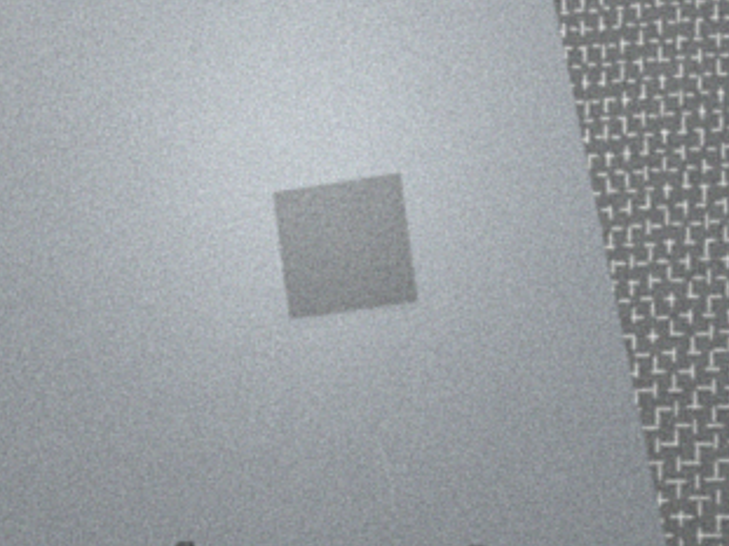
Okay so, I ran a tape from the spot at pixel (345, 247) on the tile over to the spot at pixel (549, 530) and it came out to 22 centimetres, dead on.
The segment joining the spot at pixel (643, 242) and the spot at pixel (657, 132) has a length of 6.8 centimetres.
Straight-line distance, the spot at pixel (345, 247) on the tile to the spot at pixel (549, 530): 22 centimetres.
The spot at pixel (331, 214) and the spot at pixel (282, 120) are 6.9 centimetres apart.
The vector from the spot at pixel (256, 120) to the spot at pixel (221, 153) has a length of 3.1 centimetres.
